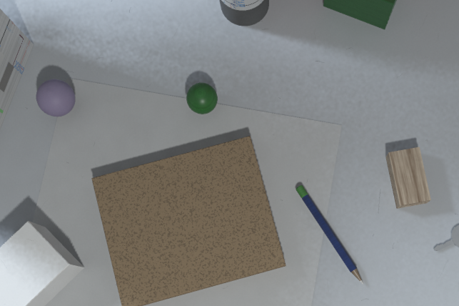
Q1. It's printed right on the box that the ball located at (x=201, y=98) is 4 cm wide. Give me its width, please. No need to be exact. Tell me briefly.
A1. Measured across, the ball located at (x=201, y=98) comes to 4 cm.

